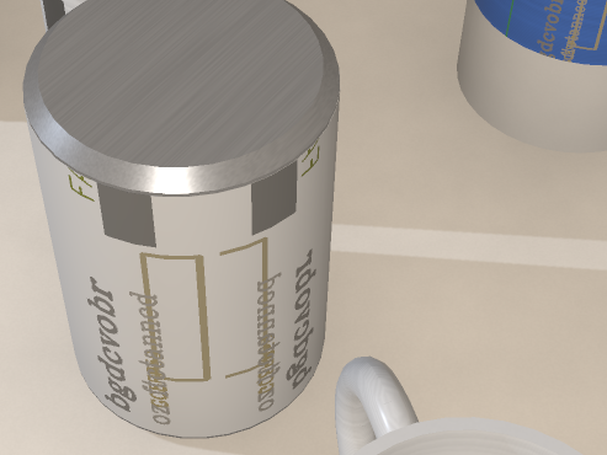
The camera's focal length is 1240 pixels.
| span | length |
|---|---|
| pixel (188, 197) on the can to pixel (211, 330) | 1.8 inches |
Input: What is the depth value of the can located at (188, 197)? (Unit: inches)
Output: 9.6 inches
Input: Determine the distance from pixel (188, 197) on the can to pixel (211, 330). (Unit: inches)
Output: 1.8 inches
